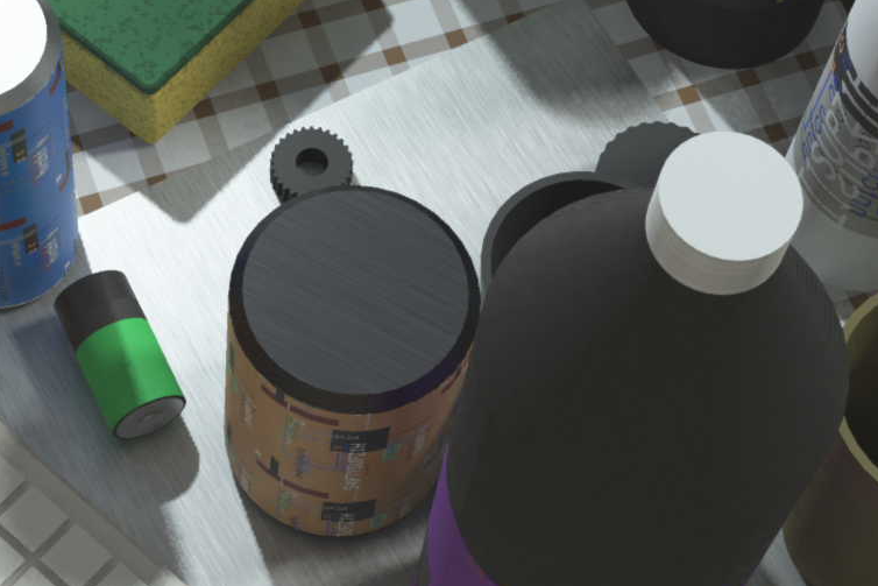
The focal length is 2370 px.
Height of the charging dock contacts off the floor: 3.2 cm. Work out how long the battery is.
Approx. 6 cm.
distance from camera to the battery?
Approx. 76 cm.
